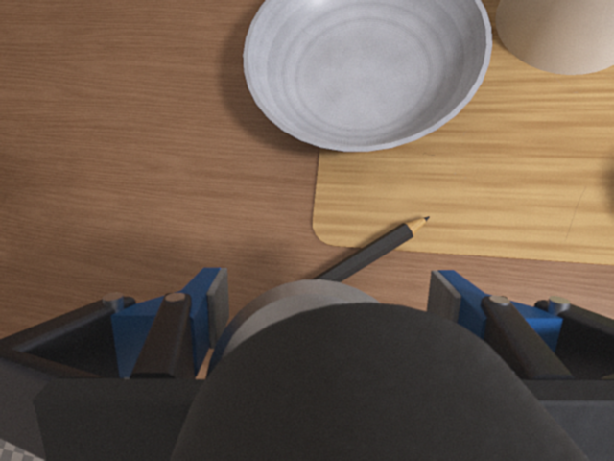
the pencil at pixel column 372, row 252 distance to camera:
21.2 centimeters
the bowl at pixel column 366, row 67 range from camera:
25.5 centimeters
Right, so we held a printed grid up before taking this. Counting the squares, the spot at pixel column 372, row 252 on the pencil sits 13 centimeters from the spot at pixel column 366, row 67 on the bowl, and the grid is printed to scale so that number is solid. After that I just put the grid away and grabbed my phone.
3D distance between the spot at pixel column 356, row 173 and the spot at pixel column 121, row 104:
18.8 centimeters
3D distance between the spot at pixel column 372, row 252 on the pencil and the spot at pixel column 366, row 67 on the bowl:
13 centimeters
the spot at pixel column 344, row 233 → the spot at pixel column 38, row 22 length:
32.7 centimeters
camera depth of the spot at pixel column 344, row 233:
22.2 centimeters
